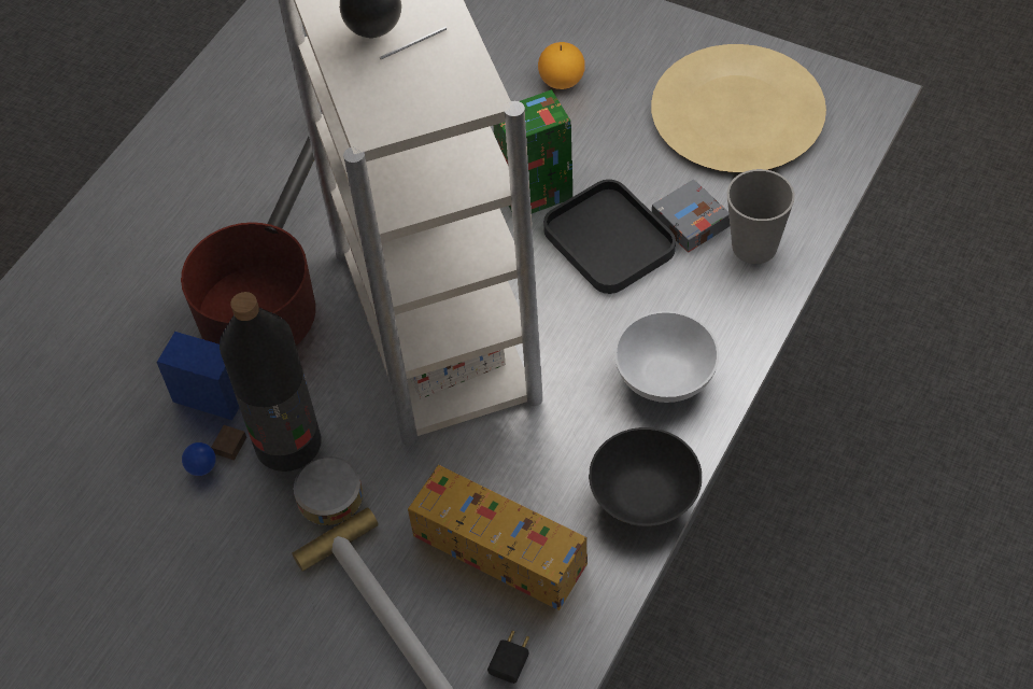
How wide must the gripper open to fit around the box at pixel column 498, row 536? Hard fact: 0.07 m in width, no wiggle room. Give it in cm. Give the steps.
Actual span ≈ 7.0 cm (your figure)
There's nothing to calculate: the width is 7.0 cm.
